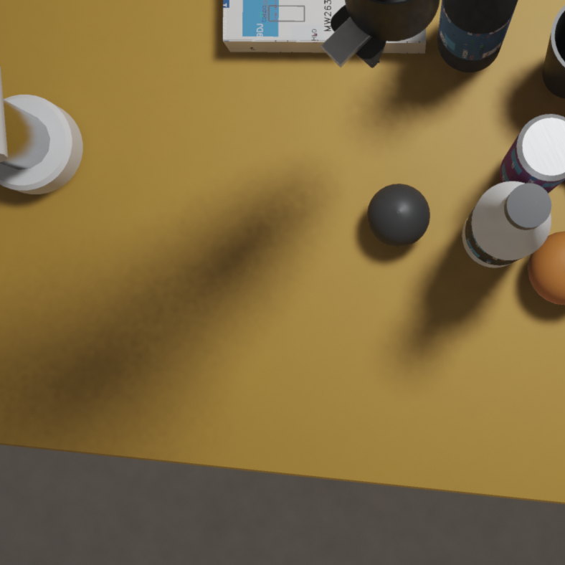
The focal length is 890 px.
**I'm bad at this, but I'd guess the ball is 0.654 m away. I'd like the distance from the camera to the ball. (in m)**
around 0.773 m

